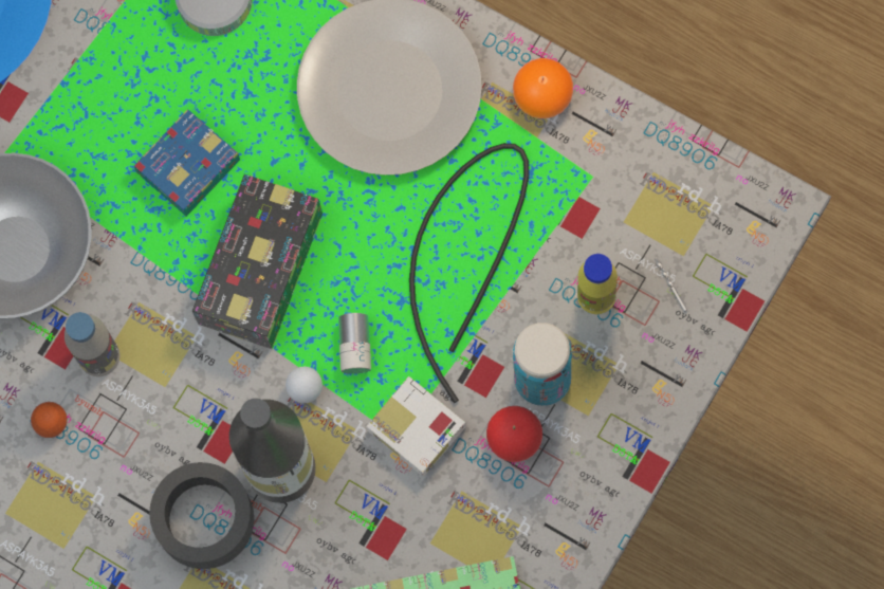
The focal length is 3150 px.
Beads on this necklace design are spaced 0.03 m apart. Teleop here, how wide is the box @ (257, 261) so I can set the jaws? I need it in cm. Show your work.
Depth ≈ 342.1 cm
Edge pixels: (217, 246), (298, 276)
Span in pixels = √((298 - 217)² + (276 - 246)²) = 86 px
Physical span = depth · span in pixels / focal length = 342.1 · 86 / 3150 = 9.3 cm
